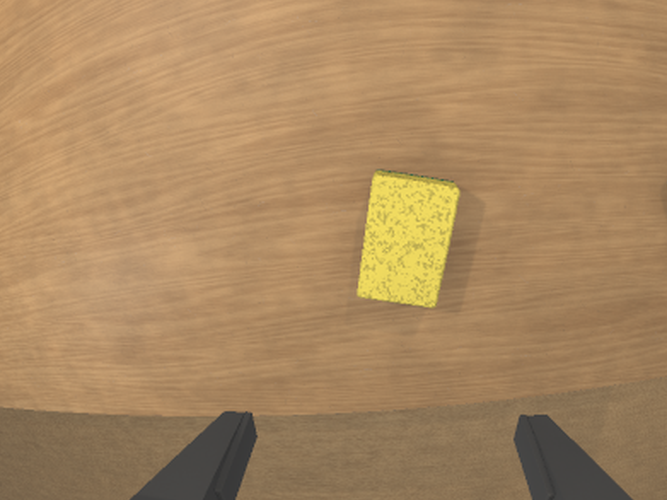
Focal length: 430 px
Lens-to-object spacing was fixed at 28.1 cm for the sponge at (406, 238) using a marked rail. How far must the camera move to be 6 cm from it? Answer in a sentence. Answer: It works out to 22.1 cm.
